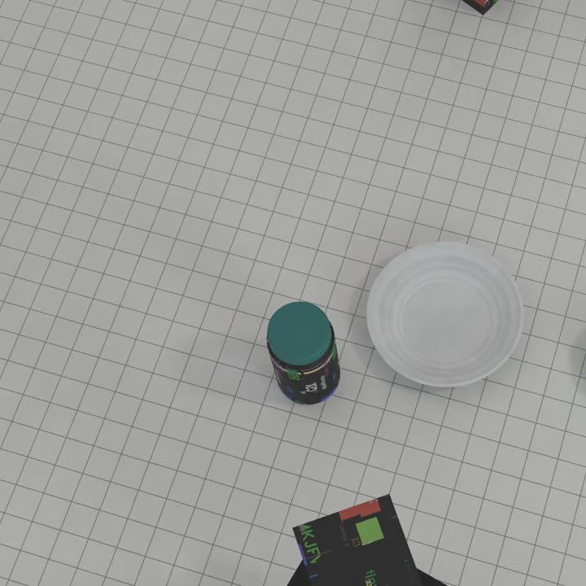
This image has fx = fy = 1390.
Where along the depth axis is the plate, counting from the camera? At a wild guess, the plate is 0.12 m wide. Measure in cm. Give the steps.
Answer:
Physical size ≈ 14.7 cm
Edge pixels: (367, 309), (523, 318)
Size in the image = √((523 − 367)² + (318 − 309)²) = 156 px
Depth = focal length × physical size ÷ size in the image = 1390 × 14.7 ÷ 156 = 131.0 cm
